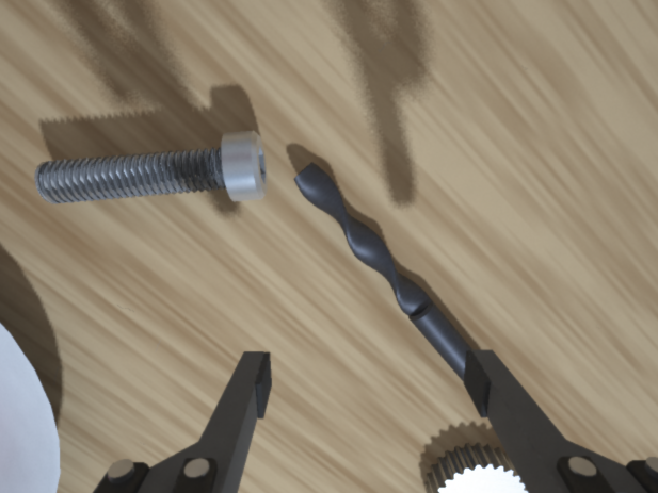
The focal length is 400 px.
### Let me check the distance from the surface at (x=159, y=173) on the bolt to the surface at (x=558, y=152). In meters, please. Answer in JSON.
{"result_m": 0.154}

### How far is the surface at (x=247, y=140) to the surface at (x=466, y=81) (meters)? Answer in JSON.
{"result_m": 0.086}

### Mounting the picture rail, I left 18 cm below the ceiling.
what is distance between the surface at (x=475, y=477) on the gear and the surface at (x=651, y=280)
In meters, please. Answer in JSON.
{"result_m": 0.119}

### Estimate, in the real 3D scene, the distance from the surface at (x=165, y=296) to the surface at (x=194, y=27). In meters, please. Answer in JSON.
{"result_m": 0.107}

